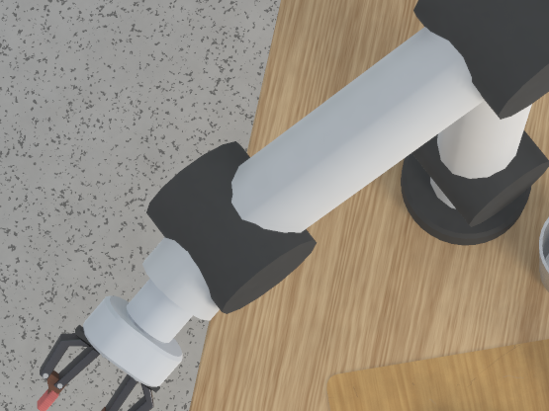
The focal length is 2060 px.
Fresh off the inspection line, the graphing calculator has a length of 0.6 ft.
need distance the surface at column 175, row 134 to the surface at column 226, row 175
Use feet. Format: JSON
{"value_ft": 3.5}
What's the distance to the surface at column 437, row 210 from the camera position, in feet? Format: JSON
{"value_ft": 6.5}
